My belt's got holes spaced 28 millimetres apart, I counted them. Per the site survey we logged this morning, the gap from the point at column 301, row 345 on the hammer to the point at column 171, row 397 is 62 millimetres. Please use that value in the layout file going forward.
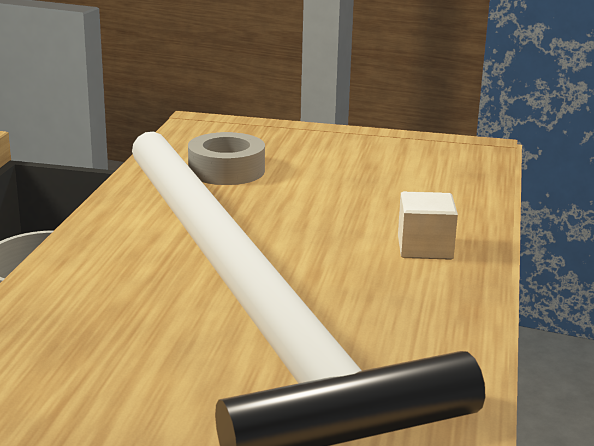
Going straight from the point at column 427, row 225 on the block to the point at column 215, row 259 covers 122 millimetres.
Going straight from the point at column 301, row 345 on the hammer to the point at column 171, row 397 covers 62 millimetres.
